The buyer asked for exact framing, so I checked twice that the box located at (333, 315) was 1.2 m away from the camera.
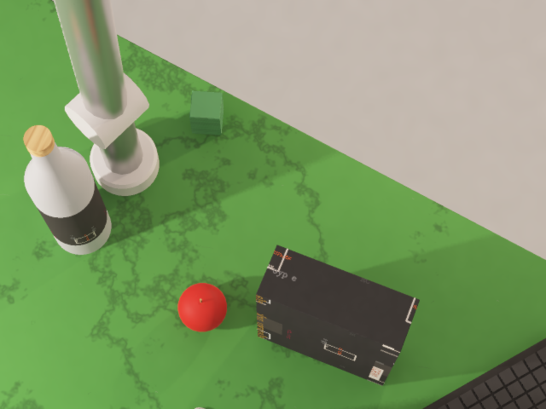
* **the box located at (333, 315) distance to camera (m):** 1.2
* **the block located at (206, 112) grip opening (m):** 0.04
